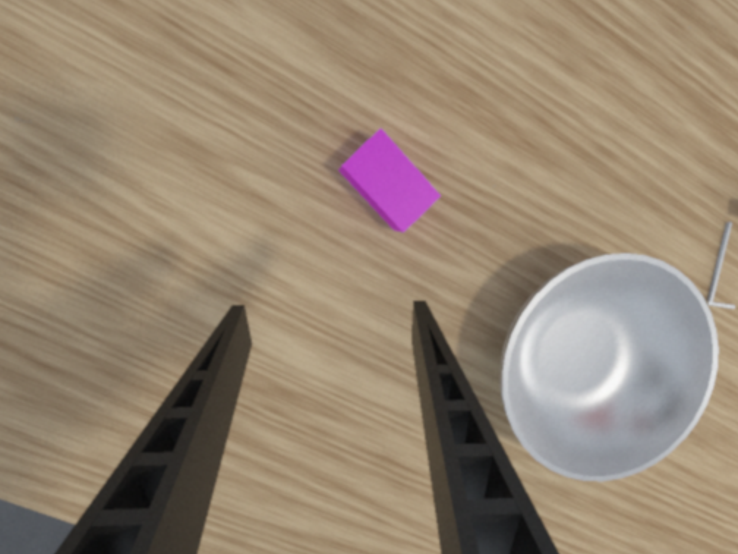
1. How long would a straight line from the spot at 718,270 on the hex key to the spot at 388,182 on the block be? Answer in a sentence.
The 3D distance between the spot at 718,270 on the hex key and the spot at 388,182 on the block comes to 0.227 metres.
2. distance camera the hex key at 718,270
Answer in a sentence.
The camera sees the hex key at 718,270 at a depth of 0.293 metres.
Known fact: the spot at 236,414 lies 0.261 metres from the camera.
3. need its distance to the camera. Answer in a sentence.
In camera coordinates, the spot at 236,414 has a depth of 0.261 metres.
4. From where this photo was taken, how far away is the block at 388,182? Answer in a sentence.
The range from the camera to the block at 388,182 is 0.232 metres.
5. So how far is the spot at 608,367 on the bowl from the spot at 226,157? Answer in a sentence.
Measured point to point, the spot at 608,367 on the bowl and the spot at 226,157 are 0.262 metres apart.
